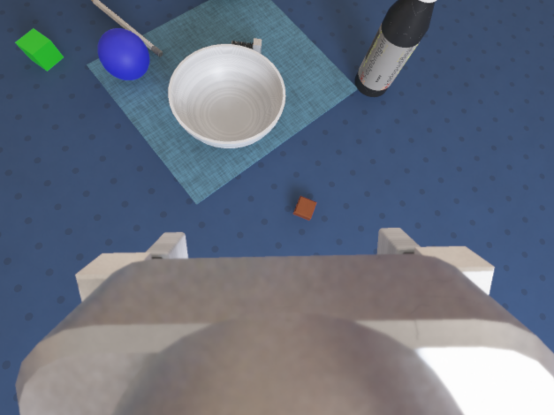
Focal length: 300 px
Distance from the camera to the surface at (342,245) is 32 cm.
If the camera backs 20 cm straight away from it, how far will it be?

52 cm

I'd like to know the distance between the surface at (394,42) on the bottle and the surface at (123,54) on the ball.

27.1 cm

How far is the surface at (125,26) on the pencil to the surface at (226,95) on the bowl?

15.1 cm

